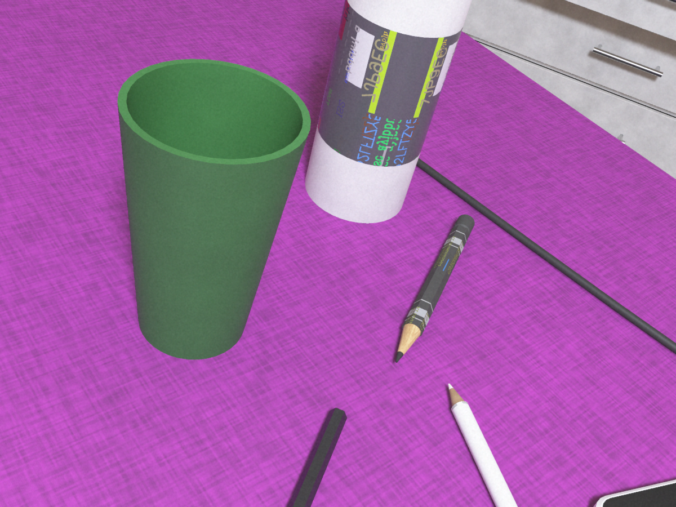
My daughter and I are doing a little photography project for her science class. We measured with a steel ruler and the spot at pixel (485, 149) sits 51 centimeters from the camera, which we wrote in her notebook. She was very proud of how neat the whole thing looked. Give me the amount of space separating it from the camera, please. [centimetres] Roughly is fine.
51 centimeters

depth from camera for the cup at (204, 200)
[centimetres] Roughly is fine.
around 26 centimeters

